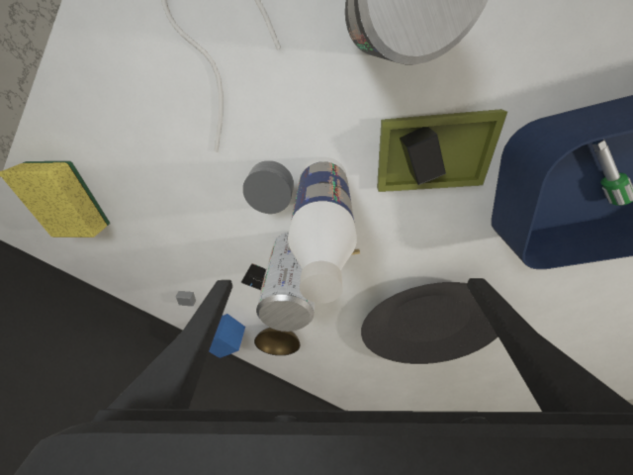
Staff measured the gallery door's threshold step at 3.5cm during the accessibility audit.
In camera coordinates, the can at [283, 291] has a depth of 27.3cm.
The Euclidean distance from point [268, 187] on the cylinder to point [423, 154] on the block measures 16.8cm.
